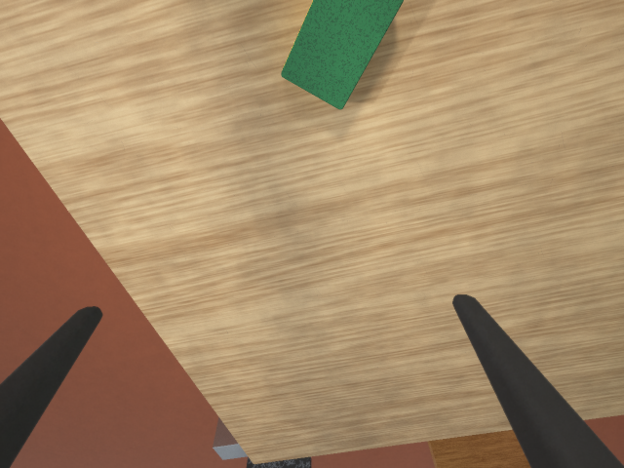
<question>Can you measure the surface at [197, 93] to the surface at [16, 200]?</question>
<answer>roughly 158.8 cm</answer>
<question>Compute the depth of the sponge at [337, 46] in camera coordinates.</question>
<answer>roughly 27.7 cm</answer>
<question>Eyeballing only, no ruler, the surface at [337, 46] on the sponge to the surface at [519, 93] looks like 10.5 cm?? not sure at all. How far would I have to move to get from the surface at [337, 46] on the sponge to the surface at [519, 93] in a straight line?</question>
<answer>roughly 19.8 cm</answer>
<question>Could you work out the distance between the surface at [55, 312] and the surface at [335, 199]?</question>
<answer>roughly 204 cm</answer>
